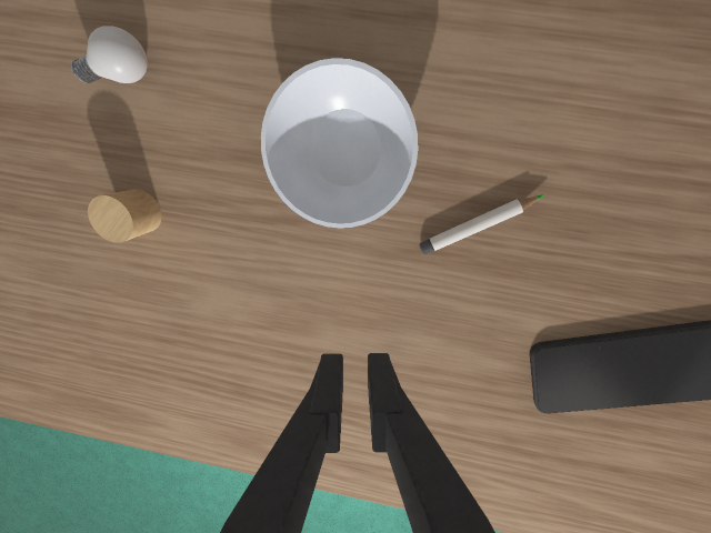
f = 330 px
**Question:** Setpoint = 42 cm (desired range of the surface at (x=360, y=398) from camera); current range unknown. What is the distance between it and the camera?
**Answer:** Roughly 31.1 cm.

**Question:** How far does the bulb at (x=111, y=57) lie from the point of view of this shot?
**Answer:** The camera is 20 cm from the bulb at (x=111, y=57).

